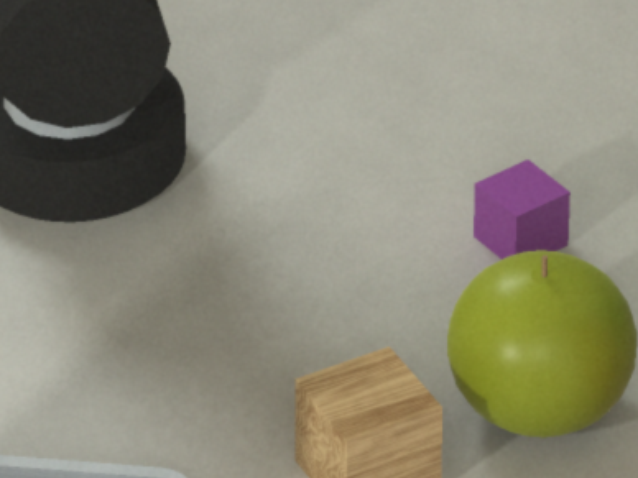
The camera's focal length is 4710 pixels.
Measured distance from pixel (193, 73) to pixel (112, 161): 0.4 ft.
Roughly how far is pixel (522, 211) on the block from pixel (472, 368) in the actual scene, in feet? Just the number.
0.4

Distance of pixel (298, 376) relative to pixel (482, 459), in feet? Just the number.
0.3

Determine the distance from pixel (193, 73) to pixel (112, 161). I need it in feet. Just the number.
0.4

